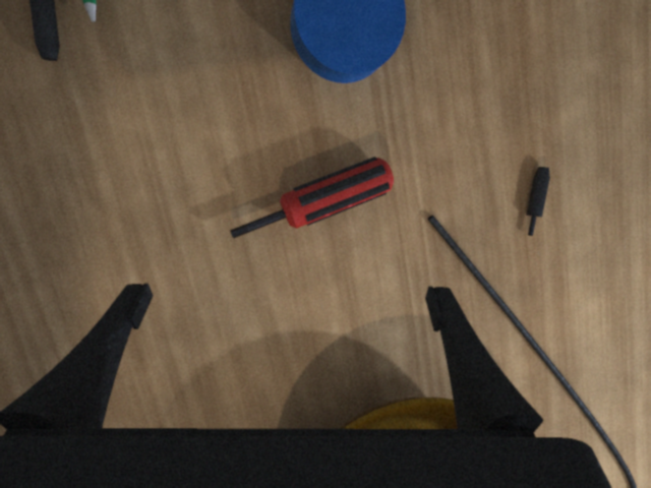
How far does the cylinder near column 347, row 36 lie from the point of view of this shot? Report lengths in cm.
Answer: 21.3
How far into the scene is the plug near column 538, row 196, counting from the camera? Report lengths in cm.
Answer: 26.6
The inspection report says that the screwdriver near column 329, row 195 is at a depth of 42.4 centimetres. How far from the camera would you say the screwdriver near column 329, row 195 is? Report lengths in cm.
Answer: 42.4
